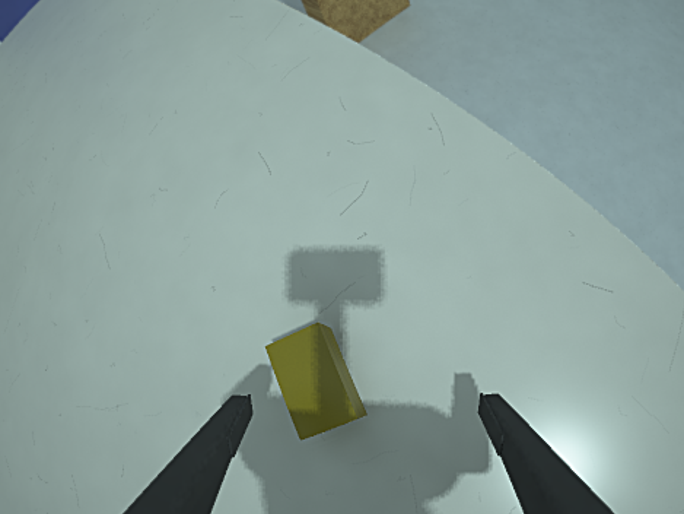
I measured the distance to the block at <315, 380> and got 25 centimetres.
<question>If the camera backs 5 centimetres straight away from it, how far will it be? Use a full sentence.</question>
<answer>It works out to 30 centimetres.</answer>
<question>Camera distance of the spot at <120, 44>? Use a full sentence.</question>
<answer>The distance between the lens and the spot at <120, 44> is 50.8 centimetres.</answer>
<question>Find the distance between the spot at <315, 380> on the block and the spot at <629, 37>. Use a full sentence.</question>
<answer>Between the spot at <315, 380> on the block and the spot at <629, 37>, the distance is 239 centimetres.</answer>
